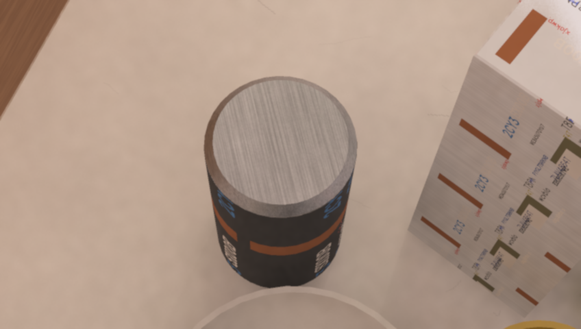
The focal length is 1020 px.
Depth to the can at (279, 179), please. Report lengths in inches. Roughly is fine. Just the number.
17
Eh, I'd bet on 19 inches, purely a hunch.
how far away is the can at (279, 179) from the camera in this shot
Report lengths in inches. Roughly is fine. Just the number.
17
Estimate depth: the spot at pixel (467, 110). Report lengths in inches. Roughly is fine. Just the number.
16
